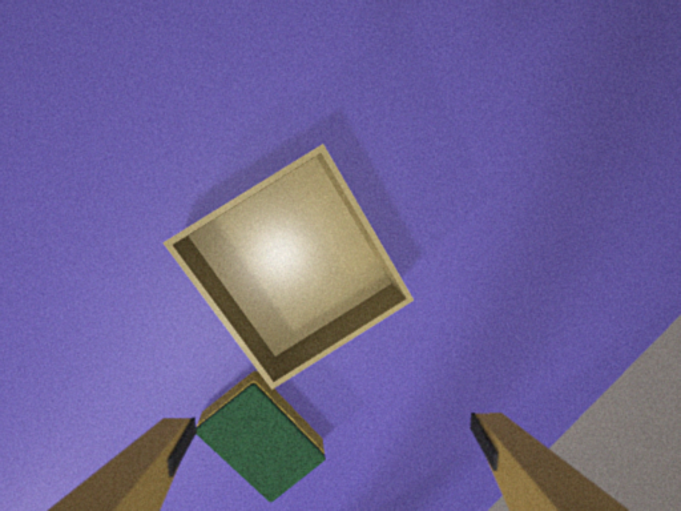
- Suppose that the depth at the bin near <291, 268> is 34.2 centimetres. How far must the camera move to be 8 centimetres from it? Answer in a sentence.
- It works out to 26.2 centimetres.
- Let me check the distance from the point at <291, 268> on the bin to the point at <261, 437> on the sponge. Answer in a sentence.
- It comes to 15.5 centimetres.
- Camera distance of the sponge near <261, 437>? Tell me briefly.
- Depth: 34.1 centimetres.
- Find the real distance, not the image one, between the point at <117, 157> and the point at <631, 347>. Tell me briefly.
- Straight line: 54.3 centimetres.
